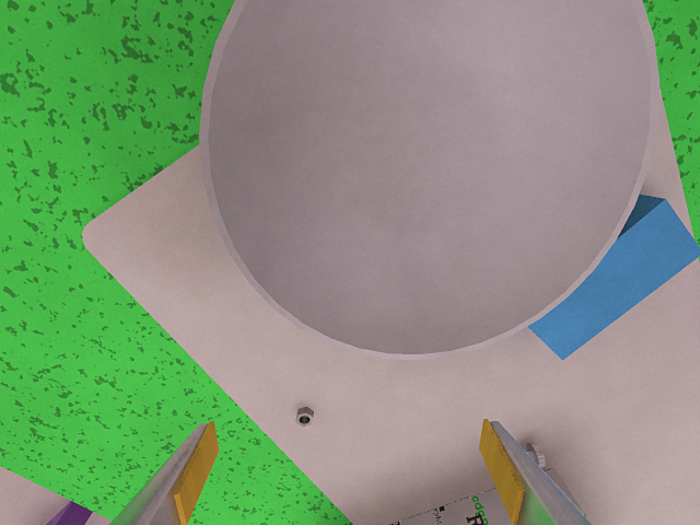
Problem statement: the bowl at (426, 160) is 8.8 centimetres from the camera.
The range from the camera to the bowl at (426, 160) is 8.8 centimetres.
